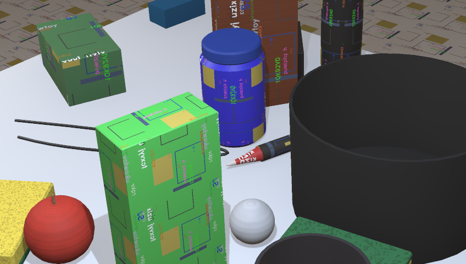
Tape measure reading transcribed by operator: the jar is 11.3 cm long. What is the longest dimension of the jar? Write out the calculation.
Actual span ≈ 11.3 cm, as given
There's nothing to calculate: the length is 11.3 cm.
